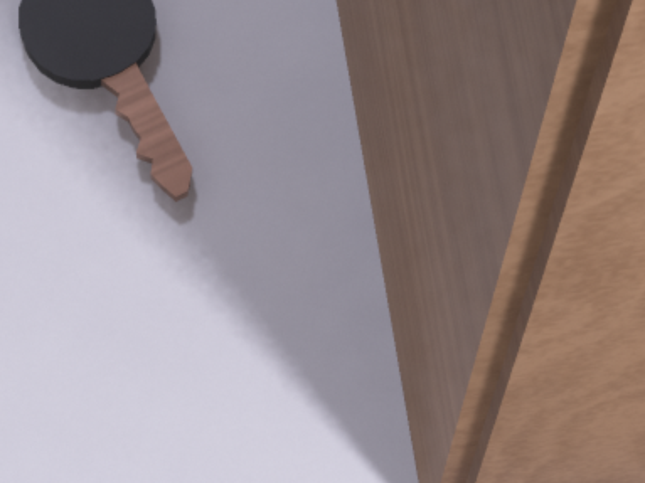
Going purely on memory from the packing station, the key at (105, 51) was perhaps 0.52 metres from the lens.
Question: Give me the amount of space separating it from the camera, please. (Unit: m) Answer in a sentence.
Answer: The depth of the key at (105, 51) is 0.403 metres.

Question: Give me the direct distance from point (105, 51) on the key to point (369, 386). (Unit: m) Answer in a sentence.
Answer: From point (105, 51) on the key to point (369, 386) it is 0.064 metres.

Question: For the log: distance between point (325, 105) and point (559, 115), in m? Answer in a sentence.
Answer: The Euclidean distance from point (325, 105) to point (559, 115) measures 0.16 metres.

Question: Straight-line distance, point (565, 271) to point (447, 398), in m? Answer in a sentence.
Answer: The straight-line distance between point (565, 271) and point (447, 398) is 0.065 metres.

